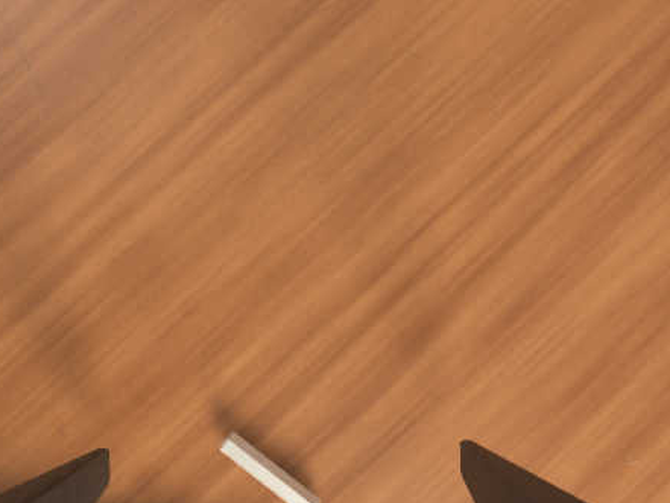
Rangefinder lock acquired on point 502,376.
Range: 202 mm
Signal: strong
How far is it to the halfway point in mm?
101 mm
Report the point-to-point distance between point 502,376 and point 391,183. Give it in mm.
84 mm
